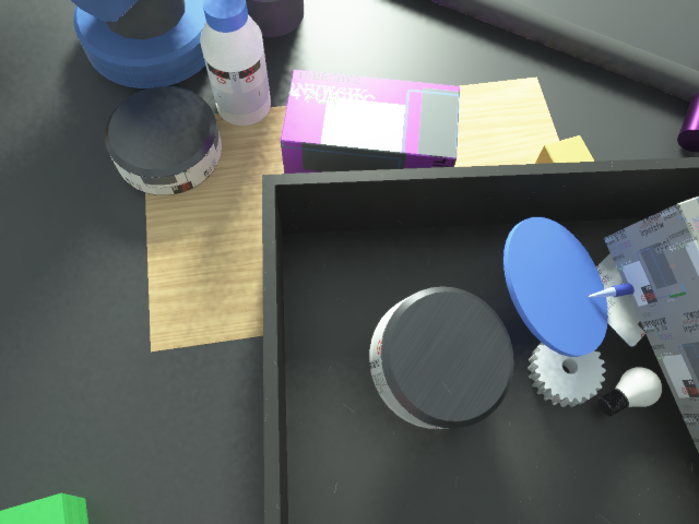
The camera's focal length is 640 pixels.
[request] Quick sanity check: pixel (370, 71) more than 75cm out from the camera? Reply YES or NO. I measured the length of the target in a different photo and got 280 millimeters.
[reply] NO.
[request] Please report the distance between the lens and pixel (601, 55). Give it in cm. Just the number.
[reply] 55.3
